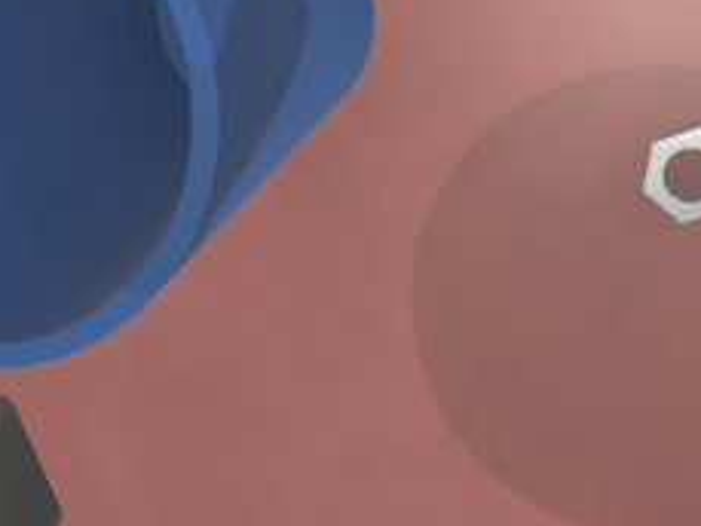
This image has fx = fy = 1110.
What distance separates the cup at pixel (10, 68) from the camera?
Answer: The cup at pixel (10, 68) sits about 183 mm away.
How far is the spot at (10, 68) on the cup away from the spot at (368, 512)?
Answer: 120 mm or so.
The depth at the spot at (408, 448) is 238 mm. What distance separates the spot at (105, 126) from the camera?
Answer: It's 196 mm away.
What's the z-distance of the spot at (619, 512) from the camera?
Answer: The camera is 229 mm from the spot at (619, 512).
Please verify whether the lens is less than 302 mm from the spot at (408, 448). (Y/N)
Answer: Y
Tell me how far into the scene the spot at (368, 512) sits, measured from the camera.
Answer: The depth is 245 mm.
